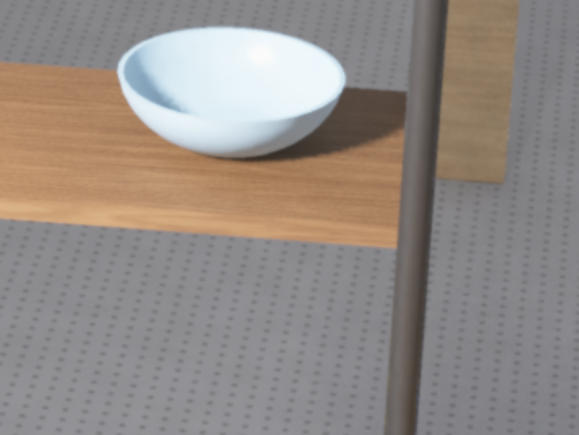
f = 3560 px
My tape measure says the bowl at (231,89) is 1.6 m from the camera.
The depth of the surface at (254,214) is 1.5 m.
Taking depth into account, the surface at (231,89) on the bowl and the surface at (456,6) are 1.9 m apart.
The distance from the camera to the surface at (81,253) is 3.4 m.
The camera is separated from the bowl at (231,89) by 1.6 m.
